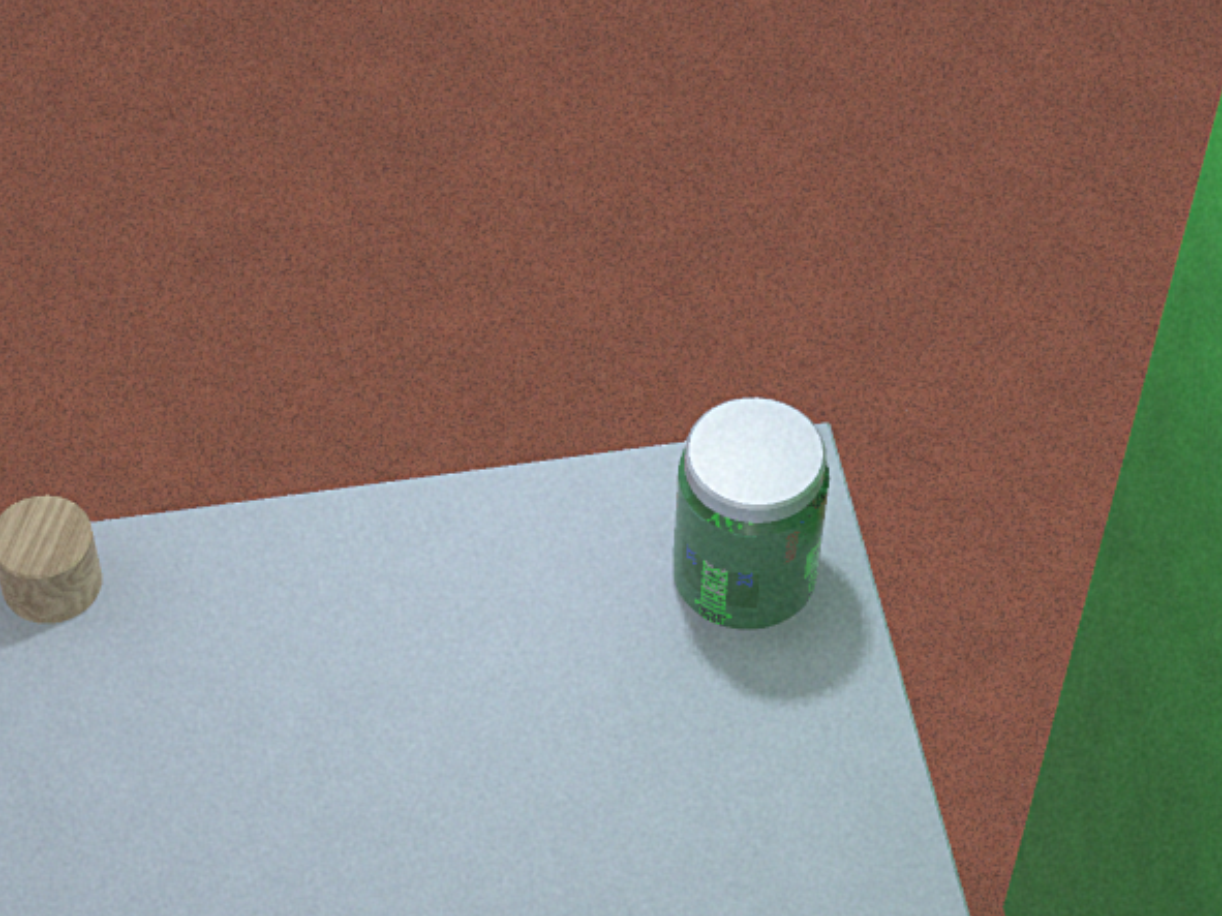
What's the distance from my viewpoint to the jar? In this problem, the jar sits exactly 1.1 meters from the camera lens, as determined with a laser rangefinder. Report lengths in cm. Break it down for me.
Distance from the camera = 110.0 cm (your figure)
Answer: 110.0 cm
